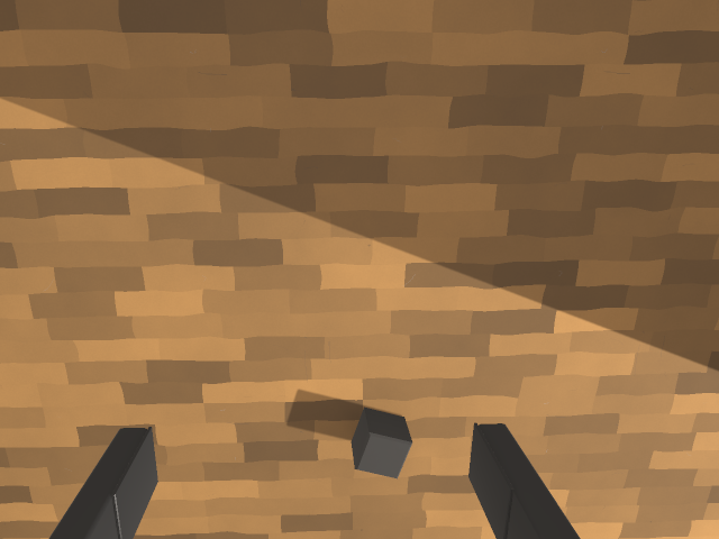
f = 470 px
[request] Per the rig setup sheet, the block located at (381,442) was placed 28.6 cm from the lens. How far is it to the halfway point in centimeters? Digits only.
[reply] 14.3
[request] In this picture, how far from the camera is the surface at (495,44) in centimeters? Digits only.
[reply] 25
